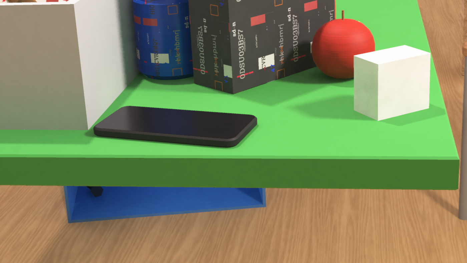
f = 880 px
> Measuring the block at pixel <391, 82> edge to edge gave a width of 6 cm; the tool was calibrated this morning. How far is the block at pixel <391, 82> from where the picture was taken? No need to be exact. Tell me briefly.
In camera coordinates, the block at pixel <391, 82> has a depth of 68 cm.
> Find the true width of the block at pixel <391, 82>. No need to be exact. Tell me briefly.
In reality, the block at pixel <391, 82> is 6 cm wide.
